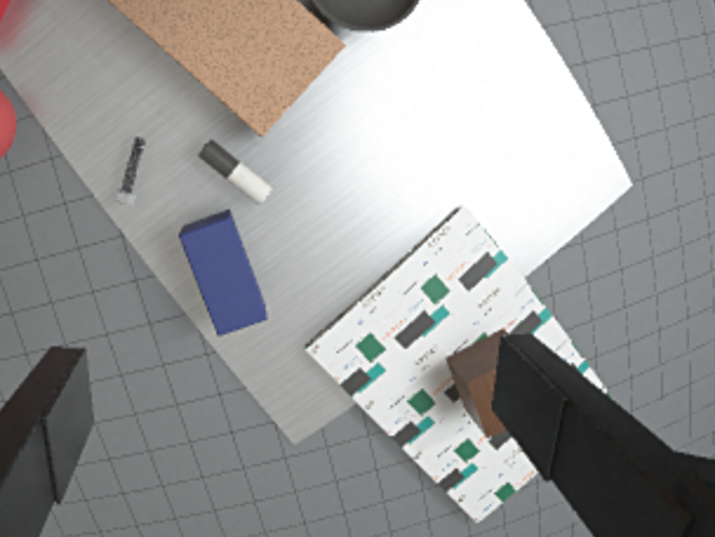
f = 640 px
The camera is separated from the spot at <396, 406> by 451 mm.
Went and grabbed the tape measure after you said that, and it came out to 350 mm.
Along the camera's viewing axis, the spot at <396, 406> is 350 mm out.
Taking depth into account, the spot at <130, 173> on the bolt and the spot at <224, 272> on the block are 69 mm apart.
